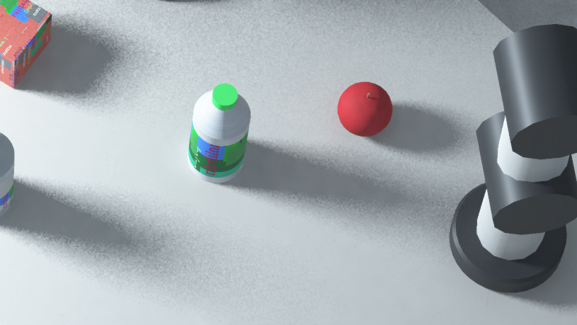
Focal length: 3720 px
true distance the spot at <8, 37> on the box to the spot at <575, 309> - 2.5 feet
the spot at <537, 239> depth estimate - 14.7 feet
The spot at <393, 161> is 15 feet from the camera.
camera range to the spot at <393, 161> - 15 feet
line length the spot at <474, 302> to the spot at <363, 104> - 0.9 feet
